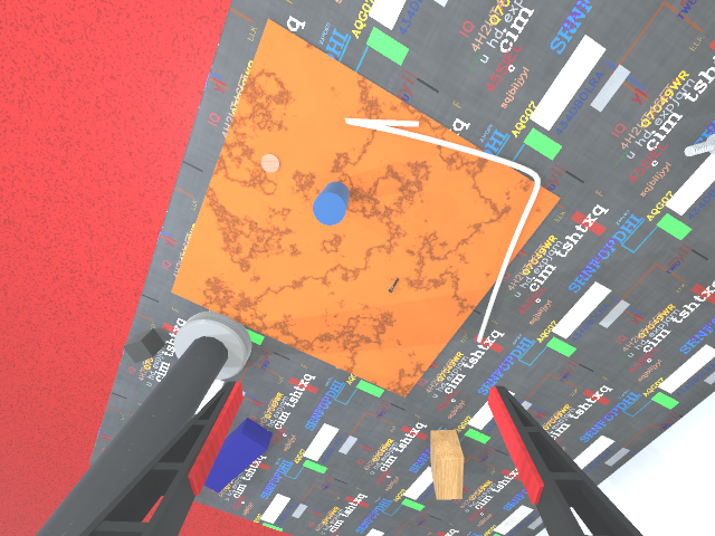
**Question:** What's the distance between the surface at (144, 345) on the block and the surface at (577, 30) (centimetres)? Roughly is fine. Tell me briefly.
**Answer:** 55 cm or so.

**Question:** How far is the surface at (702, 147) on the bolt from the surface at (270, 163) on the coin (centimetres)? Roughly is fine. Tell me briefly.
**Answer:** It's about 41 cm.

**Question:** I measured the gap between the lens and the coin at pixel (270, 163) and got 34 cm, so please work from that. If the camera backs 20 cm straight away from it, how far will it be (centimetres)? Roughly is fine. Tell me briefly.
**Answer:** That would be 54 cm.

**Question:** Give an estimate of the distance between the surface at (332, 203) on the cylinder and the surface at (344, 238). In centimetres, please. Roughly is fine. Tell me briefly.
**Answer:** It comes to 9 cm.

